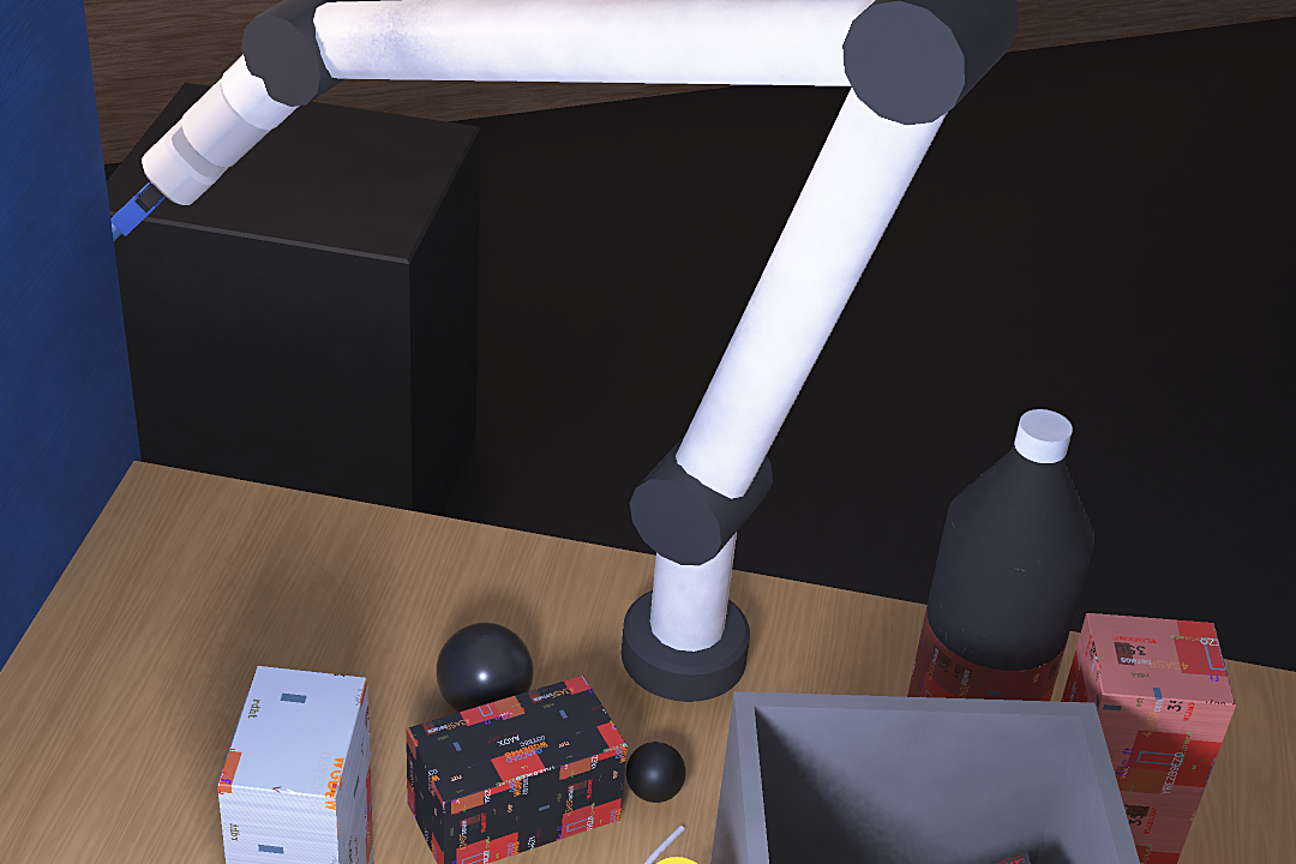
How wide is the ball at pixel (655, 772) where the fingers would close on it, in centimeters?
3.8
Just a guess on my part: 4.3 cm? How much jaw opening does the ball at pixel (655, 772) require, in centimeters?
3.8
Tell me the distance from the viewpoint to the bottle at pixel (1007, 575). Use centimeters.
113.6
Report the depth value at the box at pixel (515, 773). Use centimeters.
120.9
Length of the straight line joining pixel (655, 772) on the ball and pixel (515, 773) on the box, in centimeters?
10.7
